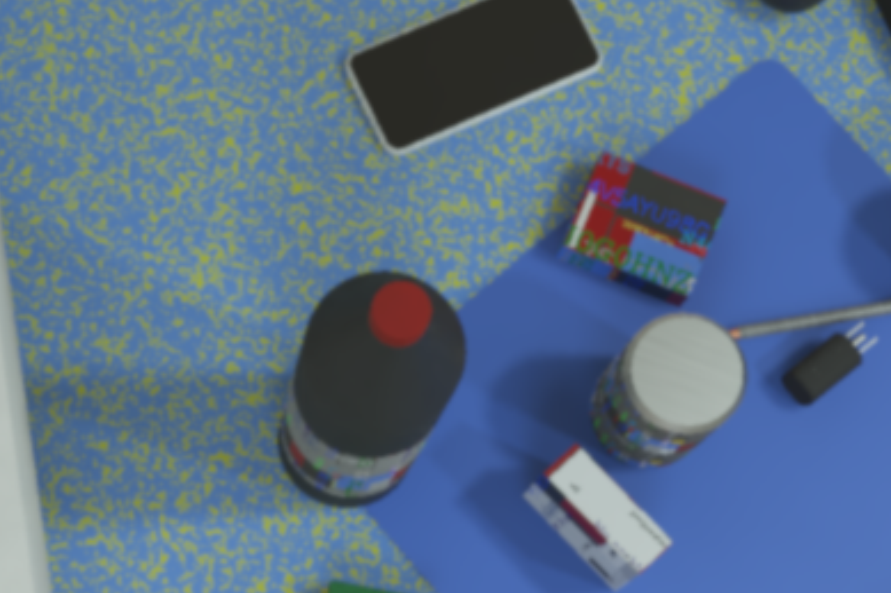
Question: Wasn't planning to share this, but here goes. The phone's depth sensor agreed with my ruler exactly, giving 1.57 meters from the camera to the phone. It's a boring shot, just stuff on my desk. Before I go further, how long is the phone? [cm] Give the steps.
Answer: Depth ≈ 157.0 cm (given)
Opposite edges: (365, 109), (579, 16)
Span in pixels = sqrt((579 - 365)^2 + (109 - 16)^2) = 233 px
Focal length ≈ 2260 px
Real span = depth * span in pixels / focal length = 157.0 * 233 / 2260 = 16.2 cm
